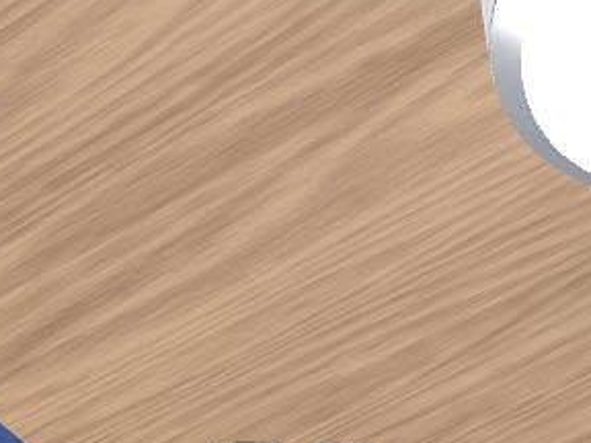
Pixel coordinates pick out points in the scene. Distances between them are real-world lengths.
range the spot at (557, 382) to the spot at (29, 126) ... 6.9 inches.
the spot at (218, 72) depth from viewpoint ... 12.5 inches.
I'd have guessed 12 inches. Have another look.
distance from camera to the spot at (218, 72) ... 12.5 inches.
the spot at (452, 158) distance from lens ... 12.9 inches.
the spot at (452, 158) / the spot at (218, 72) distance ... 2.7 inches.
